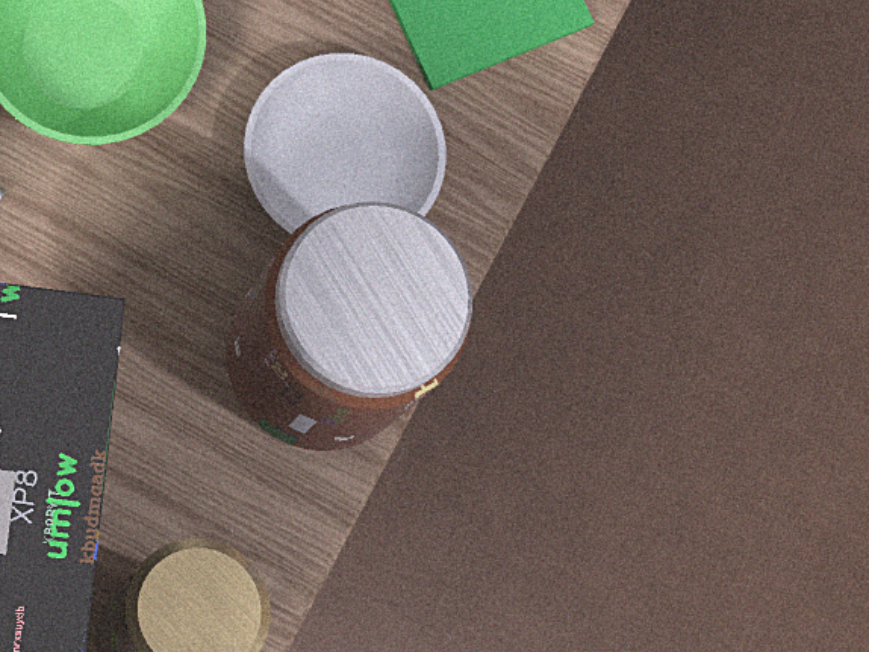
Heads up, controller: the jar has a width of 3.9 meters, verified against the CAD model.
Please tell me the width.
Roughly 0.07 meters. The 3.9 meters figure must have the wrong number or unit.
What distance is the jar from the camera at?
1.22 meters
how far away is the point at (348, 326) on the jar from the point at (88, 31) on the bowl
0.22 meters
